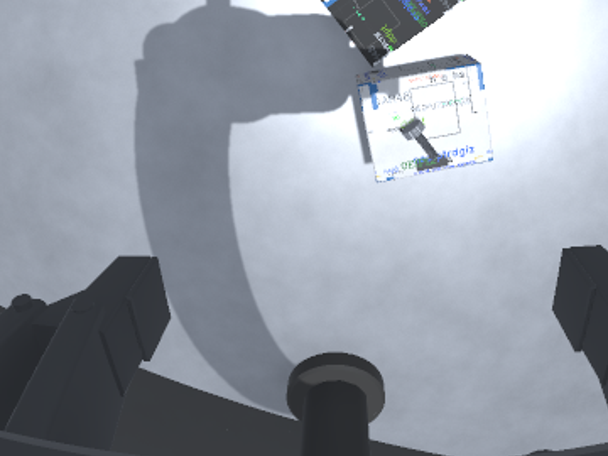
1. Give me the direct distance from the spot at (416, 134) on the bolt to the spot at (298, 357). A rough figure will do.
About 24 centimetres.
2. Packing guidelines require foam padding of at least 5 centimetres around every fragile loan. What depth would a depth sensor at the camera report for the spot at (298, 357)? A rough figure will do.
About 47 centimetres.
